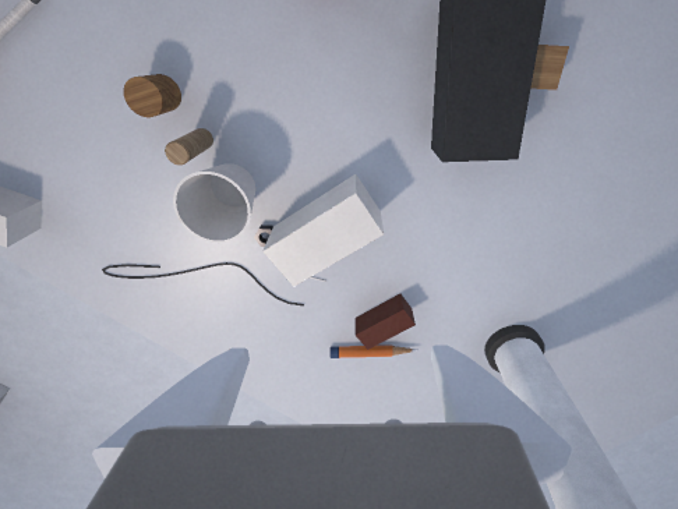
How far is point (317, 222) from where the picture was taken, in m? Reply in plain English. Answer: Looks like 0.424 m.
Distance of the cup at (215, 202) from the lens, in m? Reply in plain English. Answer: Close to 0.484 m.
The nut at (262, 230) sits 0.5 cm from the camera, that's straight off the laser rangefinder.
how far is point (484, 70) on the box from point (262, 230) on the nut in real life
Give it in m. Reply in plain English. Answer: approx 0.312 m
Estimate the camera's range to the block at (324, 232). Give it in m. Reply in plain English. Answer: About 0.43 m from the camera.
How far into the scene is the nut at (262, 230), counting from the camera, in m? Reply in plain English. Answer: It looks closer to 0.498 m, so I'd double-check that 0.5 cm.
